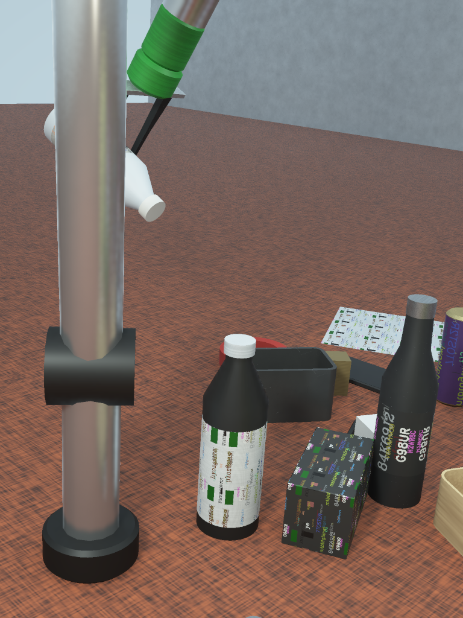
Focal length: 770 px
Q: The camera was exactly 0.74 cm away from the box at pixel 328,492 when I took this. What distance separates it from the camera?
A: That 0.74 cm doesn't fit this picture. I'd estimate 0.738 meters.
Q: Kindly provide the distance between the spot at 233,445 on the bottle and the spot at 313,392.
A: 0.297 meters
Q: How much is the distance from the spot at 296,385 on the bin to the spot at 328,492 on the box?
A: 0.278 meters
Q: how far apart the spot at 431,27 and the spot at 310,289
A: 3.062 meters
